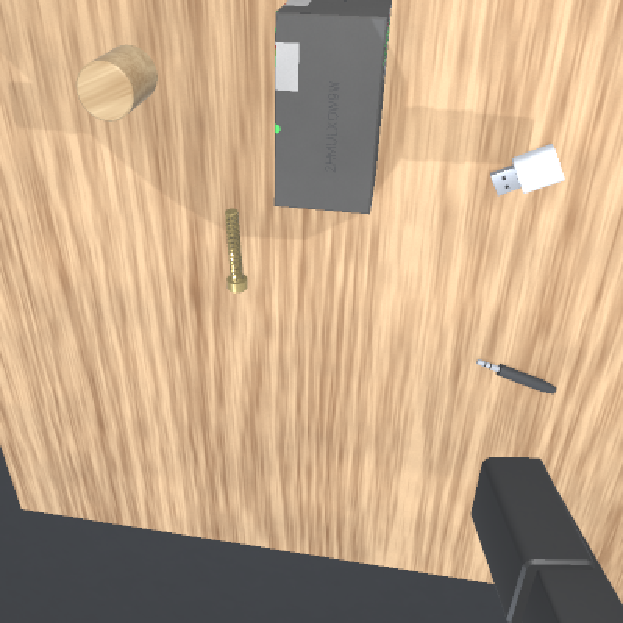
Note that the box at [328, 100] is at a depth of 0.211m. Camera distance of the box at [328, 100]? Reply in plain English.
The depth is 0.211m.
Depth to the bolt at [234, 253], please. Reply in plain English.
It's 0.286m away.
